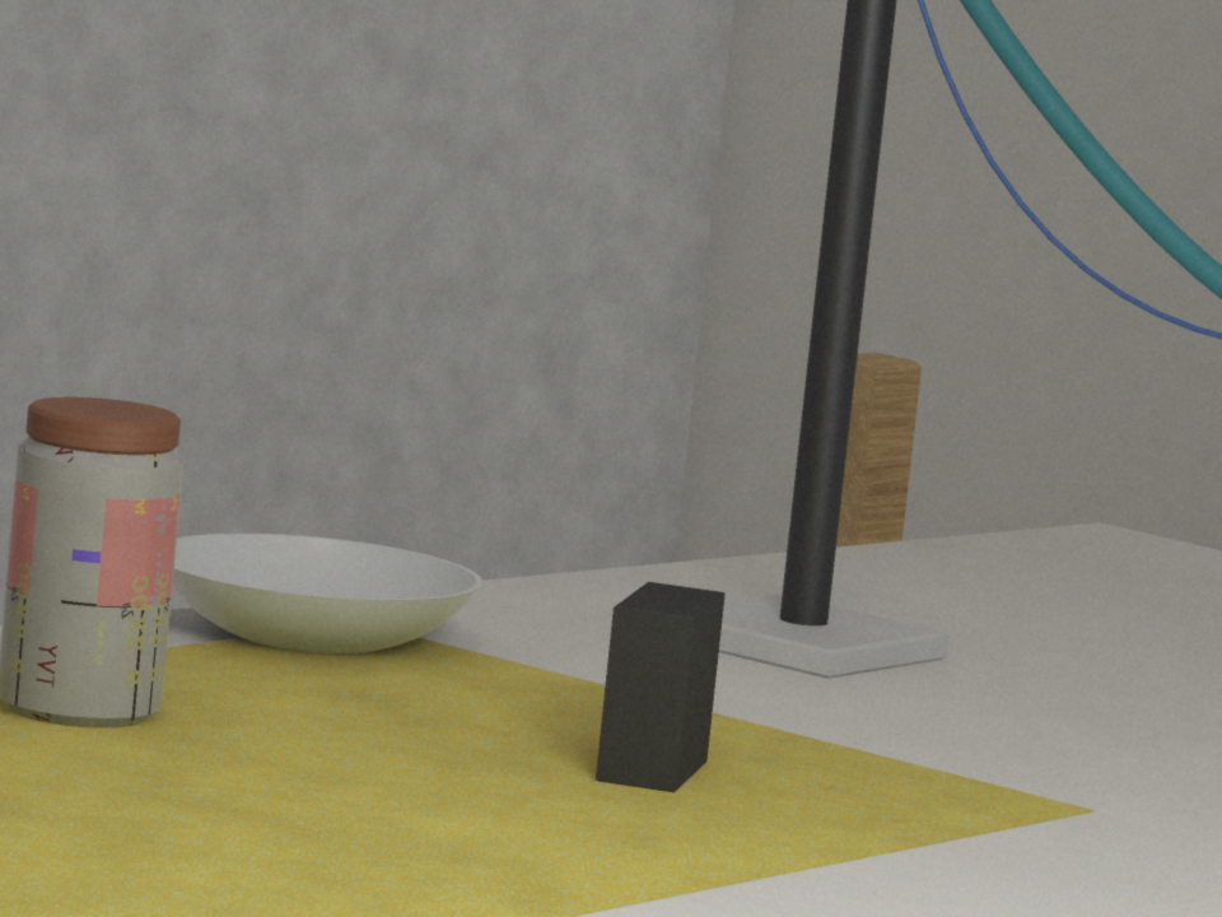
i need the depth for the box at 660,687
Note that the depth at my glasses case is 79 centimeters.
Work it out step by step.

True size: about 9.8 cm
Edge pixels: (649, 788), (671, 584)
Size in pixels = sqrt((671 - 649)^2 + (788 - 584)^2) = 205 px
Focal length: about 5350 px
Distance = focal length * true size / size in pixels = 5350 * 9.8 / 205 = 255.8 cm
